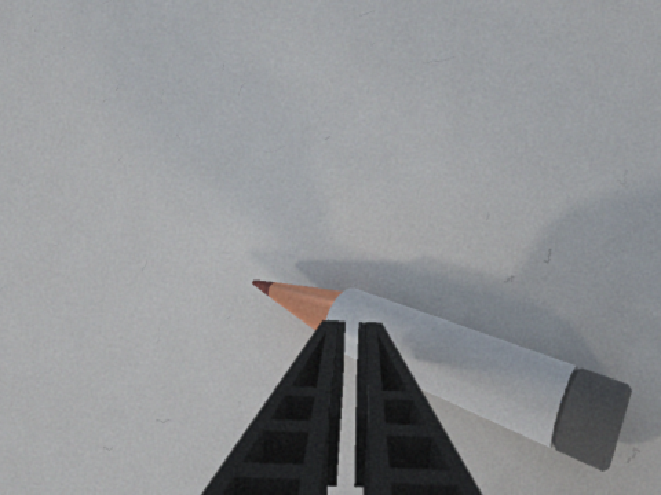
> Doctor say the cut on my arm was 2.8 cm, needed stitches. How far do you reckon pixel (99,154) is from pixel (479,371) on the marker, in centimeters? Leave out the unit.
23.4
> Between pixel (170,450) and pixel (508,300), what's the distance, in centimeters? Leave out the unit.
13.5
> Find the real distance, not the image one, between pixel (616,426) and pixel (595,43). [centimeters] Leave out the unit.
10.1
